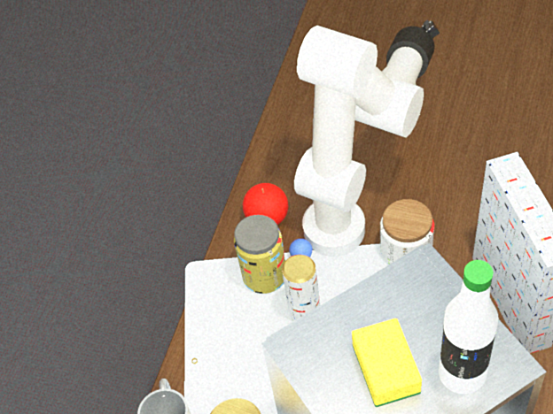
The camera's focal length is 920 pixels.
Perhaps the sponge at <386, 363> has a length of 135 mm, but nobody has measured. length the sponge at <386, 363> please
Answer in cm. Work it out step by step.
Depth ~ 113.0 cm
Opposite edges: (373, 325), (400, 399)
Apparent size = sqrt((400 - 373)**2 + (399 - 325)**2) = 79 px
True size = depth * apparent size / focal length = 113.0 * 79 / 920 = 9.7 cm
